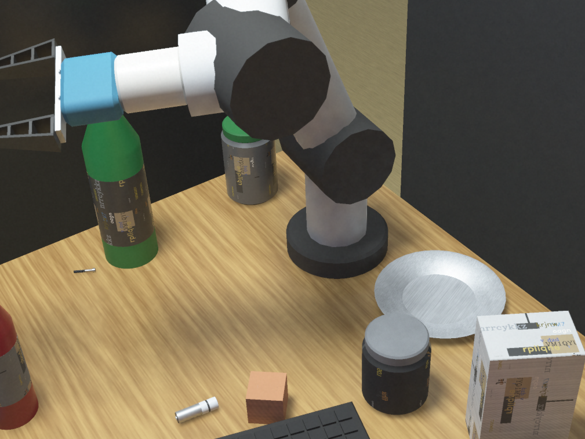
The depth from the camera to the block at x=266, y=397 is 40.6 inches.
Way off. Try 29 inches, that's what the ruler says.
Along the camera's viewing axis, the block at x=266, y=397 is 29 inches out.
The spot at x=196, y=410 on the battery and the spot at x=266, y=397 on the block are 2.5 inches apart.
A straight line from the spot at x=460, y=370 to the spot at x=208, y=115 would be 22 inches long.
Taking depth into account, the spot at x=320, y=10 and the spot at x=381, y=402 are 91.3 inches apart.
